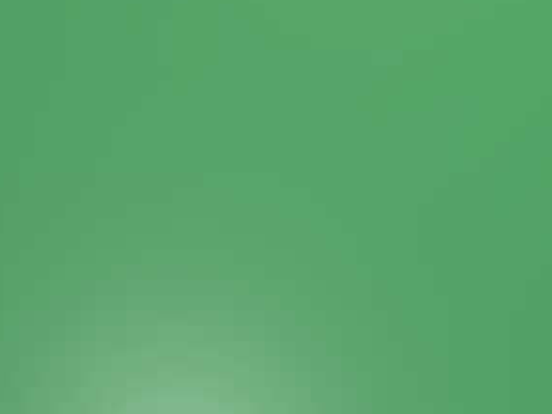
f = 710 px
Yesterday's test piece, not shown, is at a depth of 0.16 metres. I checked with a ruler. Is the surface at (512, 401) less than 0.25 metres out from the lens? no
